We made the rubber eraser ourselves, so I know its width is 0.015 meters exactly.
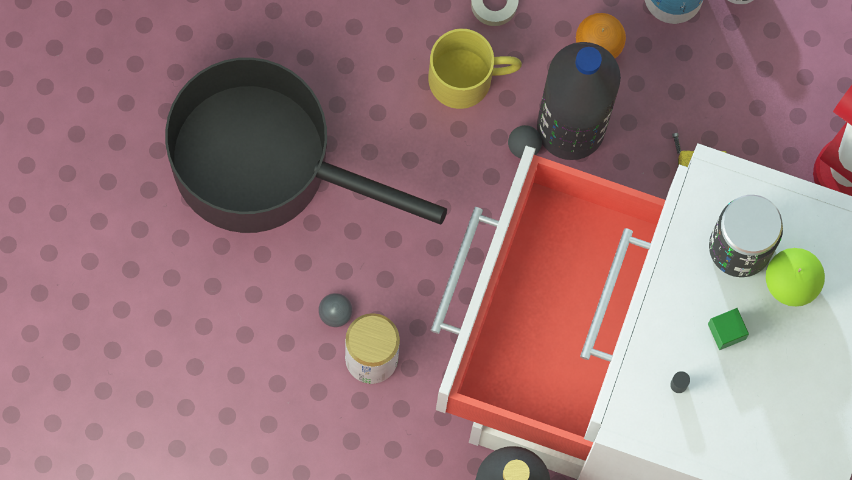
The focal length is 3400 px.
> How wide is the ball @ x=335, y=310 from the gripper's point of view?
0.04 meters
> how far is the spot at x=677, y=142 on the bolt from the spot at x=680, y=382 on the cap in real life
0.61 meters
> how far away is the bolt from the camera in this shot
4.31 meters
